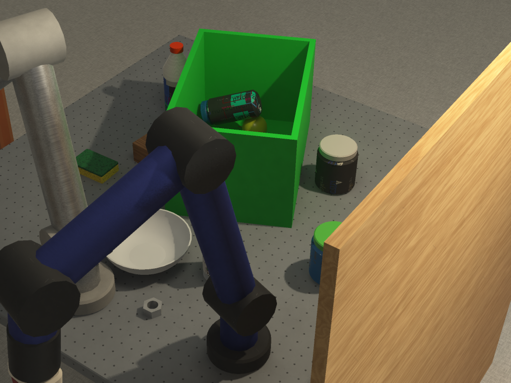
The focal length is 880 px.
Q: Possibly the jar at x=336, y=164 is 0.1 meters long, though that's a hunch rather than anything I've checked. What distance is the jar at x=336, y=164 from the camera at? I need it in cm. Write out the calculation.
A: Physical size ≈ 12.6 cm
Edge pixels: (334, 194), (339, 134)
Size in the image = √((339 − 334)² + (194 − 134)²) = 60 px
Distance = focal length × physical size ÷ size in the image = 880 × 12.6 ÷ 60 = 184.8 cm
